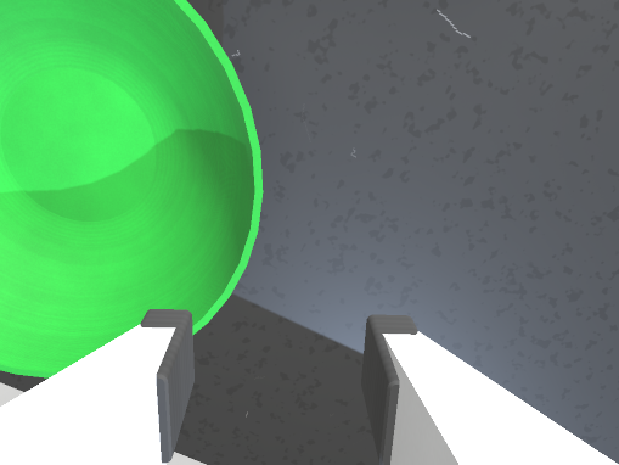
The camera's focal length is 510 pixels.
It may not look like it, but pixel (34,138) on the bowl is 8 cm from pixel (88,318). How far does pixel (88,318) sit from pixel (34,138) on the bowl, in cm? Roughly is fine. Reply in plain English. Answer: I'll go with the given 8 cm.
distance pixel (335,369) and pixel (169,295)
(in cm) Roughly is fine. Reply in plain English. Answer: I get 10 cm.
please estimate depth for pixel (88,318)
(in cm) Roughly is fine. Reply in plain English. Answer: The depth is 21 cm.
